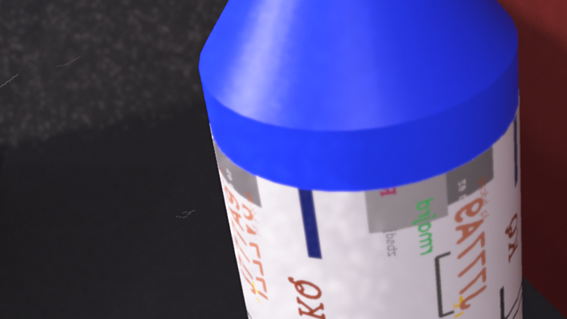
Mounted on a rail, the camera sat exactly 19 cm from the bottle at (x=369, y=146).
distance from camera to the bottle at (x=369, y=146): 19 cm
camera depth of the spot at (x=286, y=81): 19.2 cm
